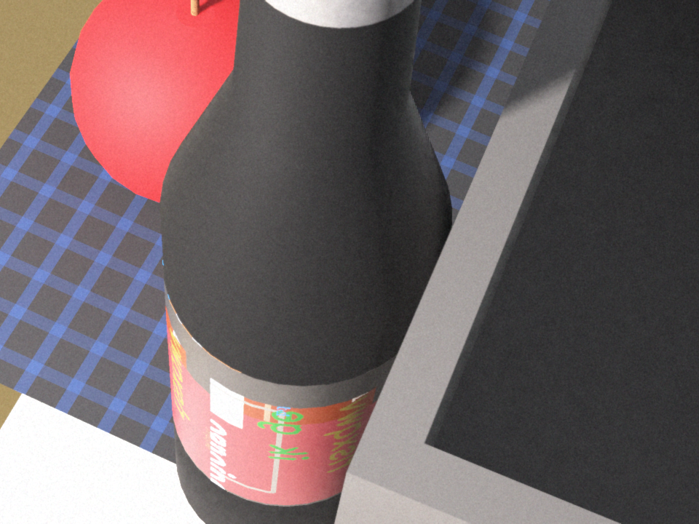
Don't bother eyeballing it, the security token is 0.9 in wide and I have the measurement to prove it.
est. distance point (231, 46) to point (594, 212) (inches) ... 5.4
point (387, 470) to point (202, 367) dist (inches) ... 3.4
